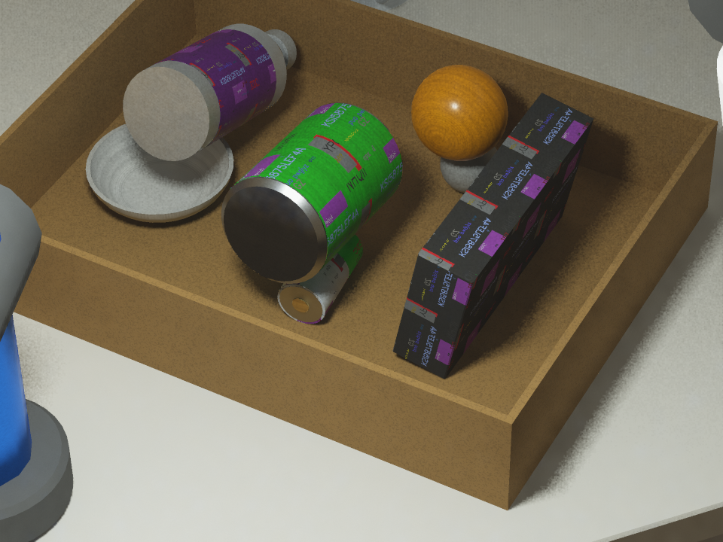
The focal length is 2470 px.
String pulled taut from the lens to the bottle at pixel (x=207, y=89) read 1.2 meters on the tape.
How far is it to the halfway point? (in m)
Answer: It works out to 0.6 meters.
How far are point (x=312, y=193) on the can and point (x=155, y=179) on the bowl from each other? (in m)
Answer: A string stretched from point (x=312, y=193) on the can to point (x=155, y=179) on the bowl would measure 0.16 meters.
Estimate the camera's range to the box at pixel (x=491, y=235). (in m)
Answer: The depth of the box at pixel (x=491, y=235) is 1.14 meters.
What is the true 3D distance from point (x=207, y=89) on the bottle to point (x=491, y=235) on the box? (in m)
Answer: Straight-line distance, point (x=207, y=89) on the bottle to point (x=491, y=235) on the box: 0.16 meters.
